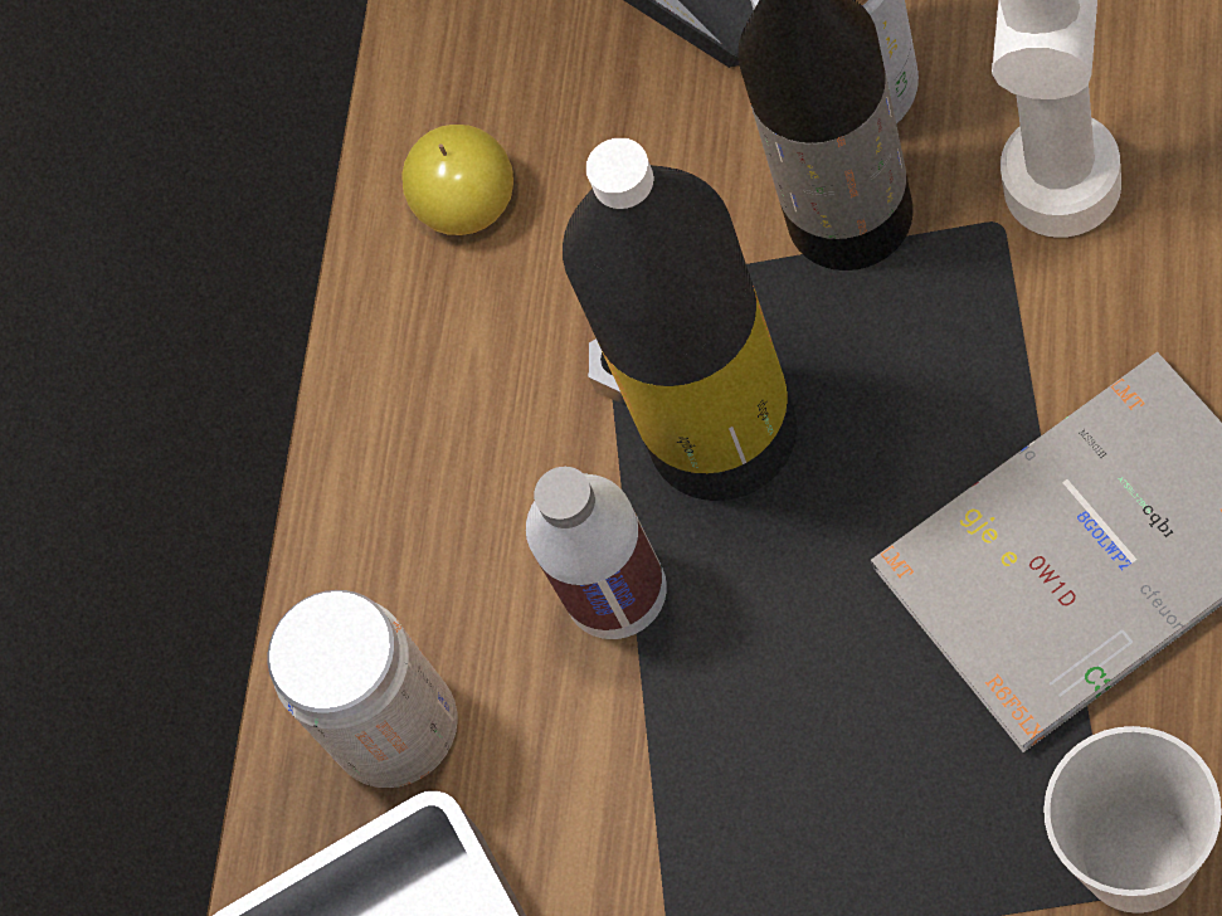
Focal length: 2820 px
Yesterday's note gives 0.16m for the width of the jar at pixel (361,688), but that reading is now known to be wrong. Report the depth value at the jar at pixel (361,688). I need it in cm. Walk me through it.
True size ≈ 7.2 cm
Edge pixels: (312, 736), (412, 642)
Size in the image = √((412 - 312)² + (736 - 642)²) = 137 px
Depth = focal length × true size / size in the image = 2820 × 7.2 / 137 = 148.2 cm
